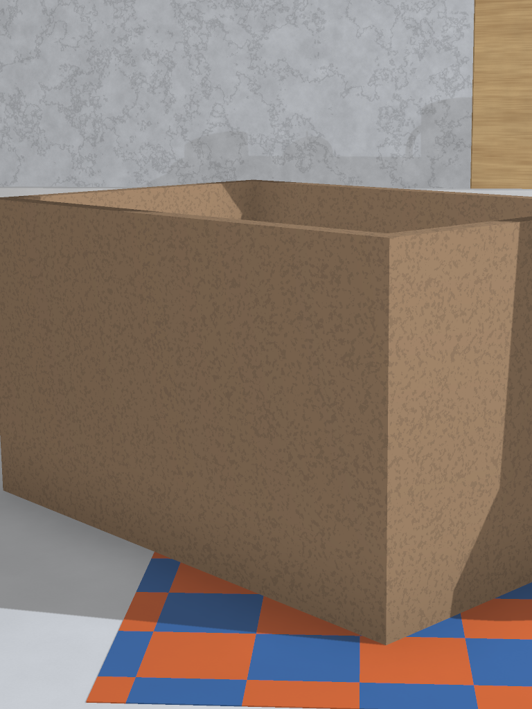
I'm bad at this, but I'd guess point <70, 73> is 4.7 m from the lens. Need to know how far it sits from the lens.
About 4.09 m

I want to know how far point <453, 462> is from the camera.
About 0.55 m

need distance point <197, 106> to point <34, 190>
About 2.772 m

